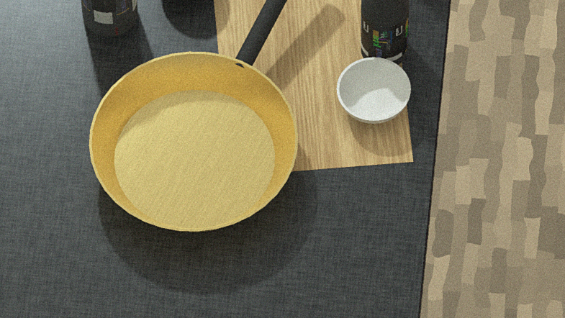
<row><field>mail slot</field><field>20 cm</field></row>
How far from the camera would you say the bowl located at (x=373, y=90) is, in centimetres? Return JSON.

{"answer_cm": 485}

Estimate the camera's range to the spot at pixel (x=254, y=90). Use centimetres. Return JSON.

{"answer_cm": 482}

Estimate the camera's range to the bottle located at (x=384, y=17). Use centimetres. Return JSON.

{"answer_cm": 477}

